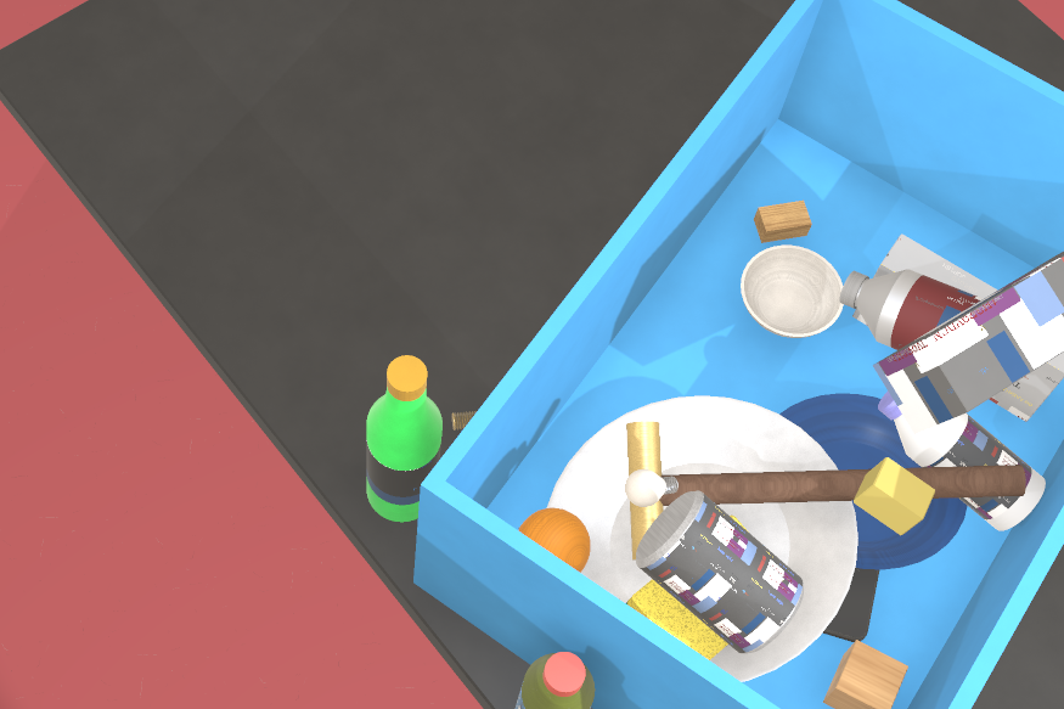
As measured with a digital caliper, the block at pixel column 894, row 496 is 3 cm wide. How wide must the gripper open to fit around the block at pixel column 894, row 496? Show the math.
Physical size: about 3.0 cm (given)
So the width is 3.0 cm.
